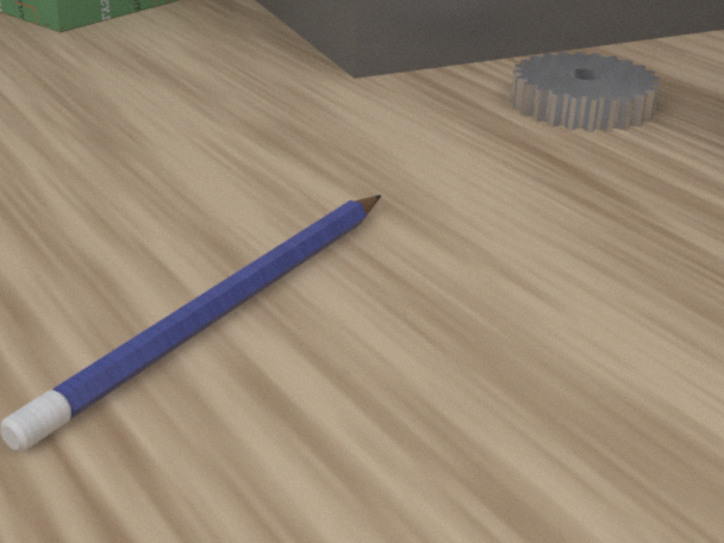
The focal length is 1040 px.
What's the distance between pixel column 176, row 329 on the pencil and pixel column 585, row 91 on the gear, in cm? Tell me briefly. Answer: Somewhere around 18.5 cm.
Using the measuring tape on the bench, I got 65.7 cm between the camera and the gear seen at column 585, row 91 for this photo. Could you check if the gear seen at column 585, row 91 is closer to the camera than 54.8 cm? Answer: No
